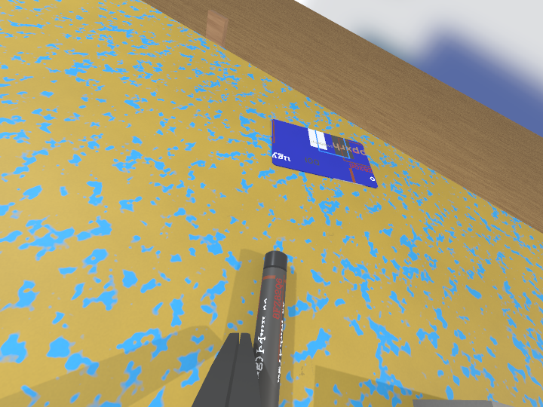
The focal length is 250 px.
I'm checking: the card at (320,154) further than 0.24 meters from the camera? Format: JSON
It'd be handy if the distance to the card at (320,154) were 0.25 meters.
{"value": false}
